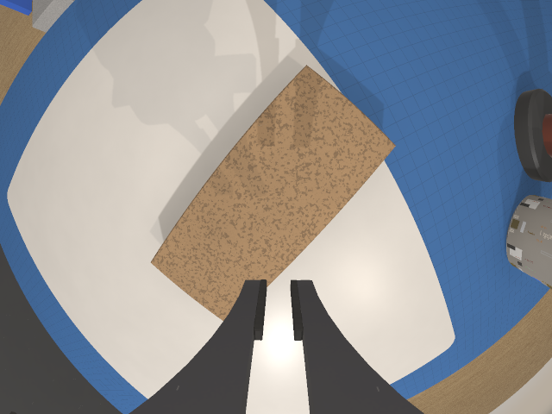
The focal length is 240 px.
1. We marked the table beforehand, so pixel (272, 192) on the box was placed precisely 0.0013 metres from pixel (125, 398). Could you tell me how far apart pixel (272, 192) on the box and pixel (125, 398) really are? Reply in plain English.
That 0.0013 metres doesn't fit this picture. I'd estimate 0.369 metres.
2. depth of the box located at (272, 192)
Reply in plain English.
The depth is 0.127 metres.
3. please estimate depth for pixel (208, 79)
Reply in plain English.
Around 0.138 metres.
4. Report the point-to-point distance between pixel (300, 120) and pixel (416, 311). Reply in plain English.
Somewhere around 0.176 metres.
